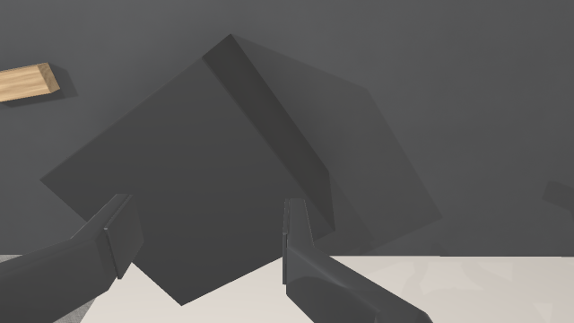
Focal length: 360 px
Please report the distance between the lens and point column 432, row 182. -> Estimated at 305 millimetres.
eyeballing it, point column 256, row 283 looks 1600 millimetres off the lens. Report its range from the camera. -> About 757 millimetres from the camera.
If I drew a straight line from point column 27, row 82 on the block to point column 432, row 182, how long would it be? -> 329 millimetres
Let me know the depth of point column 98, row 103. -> Maybe 286 millimetres.
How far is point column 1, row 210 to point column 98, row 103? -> I'd say 163 millimetres.
